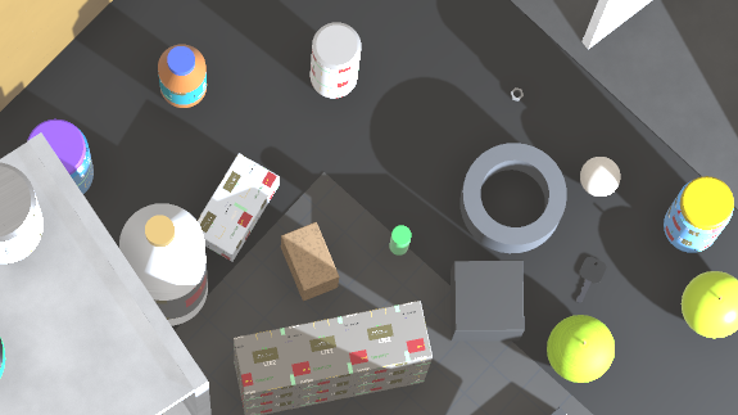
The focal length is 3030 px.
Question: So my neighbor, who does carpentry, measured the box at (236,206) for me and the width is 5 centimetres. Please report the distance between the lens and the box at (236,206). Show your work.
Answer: Real span = 5.0 cm (as stated)
Edges: (214, 194), (257, 220)
Span in the image = √((257 − 214)² + (220 − 194)²) = 50 px
Distance from the camera = focal length × real span / span in the image = 3030 × 5.0 / 50 = 303.0 cm
